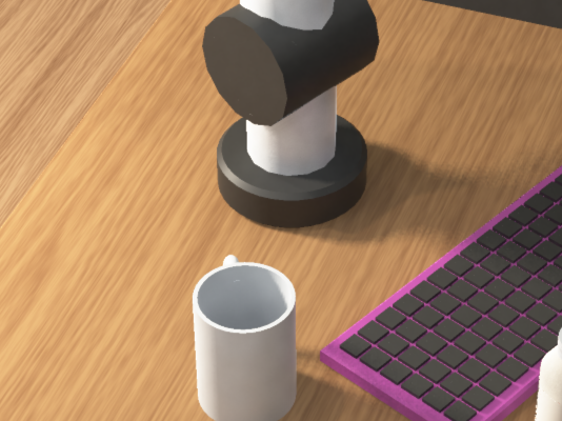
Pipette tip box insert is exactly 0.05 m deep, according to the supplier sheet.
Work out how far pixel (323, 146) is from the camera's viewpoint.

1.49 m

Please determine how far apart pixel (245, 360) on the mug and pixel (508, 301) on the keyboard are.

0.22 m

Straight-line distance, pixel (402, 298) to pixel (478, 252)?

0.08 m

